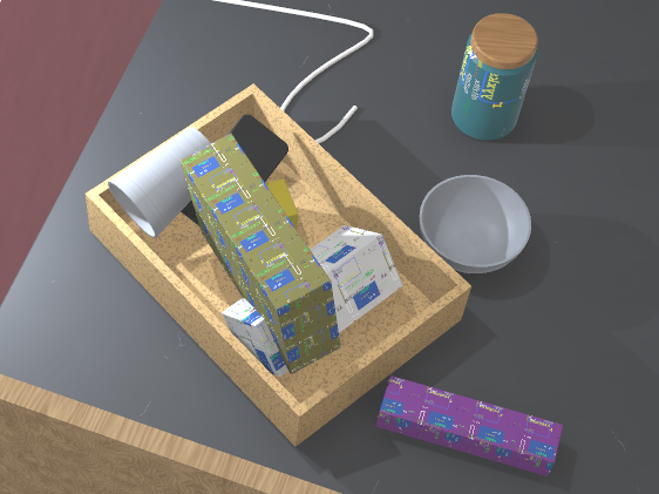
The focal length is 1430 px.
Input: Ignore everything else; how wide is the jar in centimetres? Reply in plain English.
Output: I'd put it at 8 cm.
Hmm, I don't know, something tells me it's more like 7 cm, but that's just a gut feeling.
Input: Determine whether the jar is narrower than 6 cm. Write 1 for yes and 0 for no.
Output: 0
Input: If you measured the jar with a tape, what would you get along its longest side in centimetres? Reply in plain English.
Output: 16 cm.
